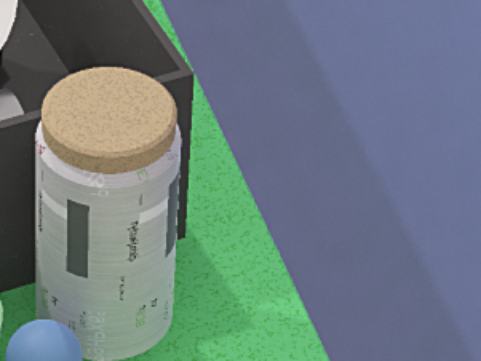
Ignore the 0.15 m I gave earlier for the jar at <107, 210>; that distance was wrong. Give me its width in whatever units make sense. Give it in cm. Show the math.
Distance: about 137.4 cm
Edge pixels: (35, 214), (176, 214)
Span in the image = 176 - 35 = 141 px
Focal length: about 2710 px
Actual span = distance * span in the image / focal length = 137.4 * 141 / 2710 = 7.1 cm
